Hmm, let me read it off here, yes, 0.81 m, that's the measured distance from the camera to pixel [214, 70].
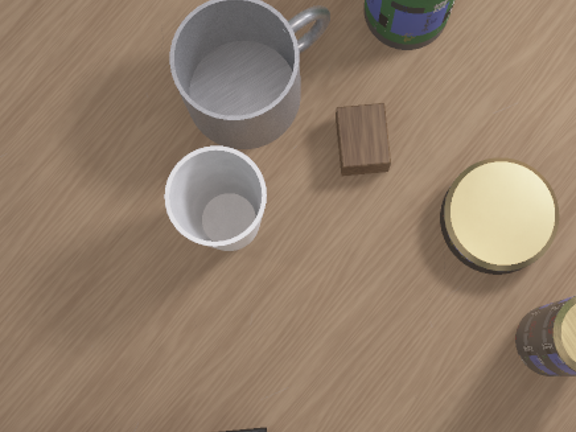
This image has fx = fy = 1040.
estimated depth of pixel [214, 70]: 0.81 m.
